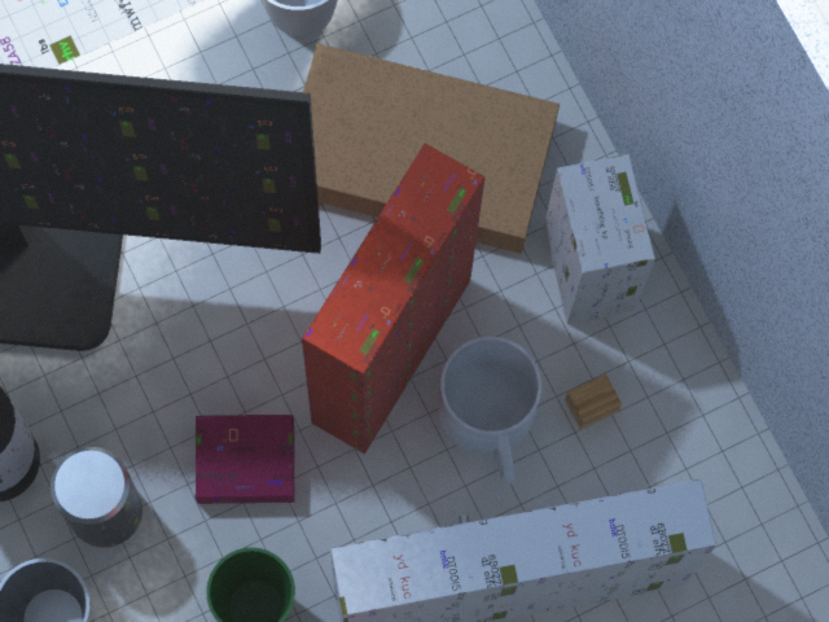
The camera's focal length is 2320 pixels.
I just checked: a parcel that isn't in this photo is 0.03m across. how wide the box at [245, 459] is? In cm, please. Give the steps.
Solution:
Depth ~ 203.8 cm
Edges: (196, 459), (293, 459)
Apparent span = 293 - 196 = 97 px
Real span = depth * apparent span / focal length = 203.8 * 97 / 2320 = 8.5 cm
